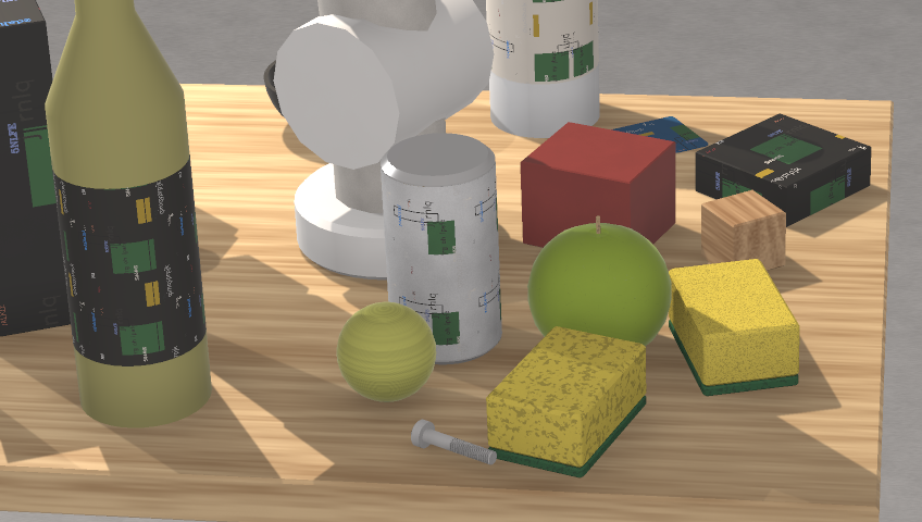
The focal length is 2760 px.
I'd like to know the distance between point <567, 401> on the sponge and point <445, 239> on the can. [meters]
Around 0.14 metres.
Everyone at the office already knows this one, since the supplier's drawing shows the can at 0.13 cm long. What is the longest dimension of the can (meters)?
About 0.13 metres, going by the photo. Is 0.13 cm a typo?
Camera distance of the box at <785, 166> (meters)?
Somewhere near 1.76 metres.
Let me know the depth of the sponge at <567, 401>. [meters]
1.49 metres or so.
